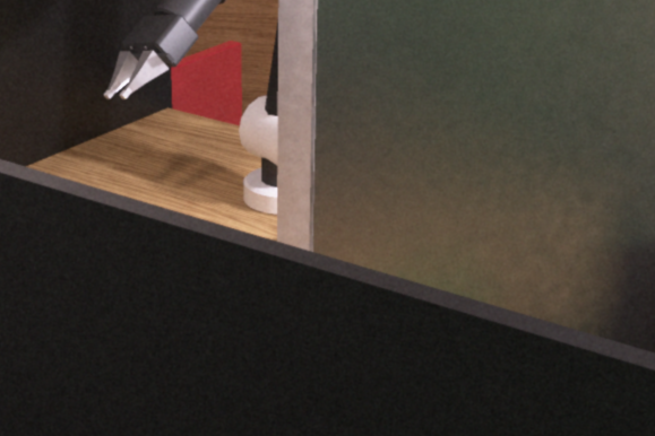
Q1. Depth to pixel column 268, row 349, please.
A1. 39.6 inches.

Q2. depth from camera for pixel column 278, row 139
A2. It's 61 inches away.

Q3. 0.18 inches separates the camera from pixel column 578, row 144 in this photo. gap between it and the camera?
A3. I think there's been a mix-up: it looks like 56.1 inches, not 0.18 inches.

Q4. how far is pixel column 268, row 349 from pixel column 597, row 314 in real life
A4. roughly 23.9 inches

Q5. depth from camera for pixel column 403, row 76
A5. Approximately 53.4 inches.

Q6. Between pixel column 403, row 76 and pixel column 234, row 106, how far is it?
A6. Just about 77.2 inches.

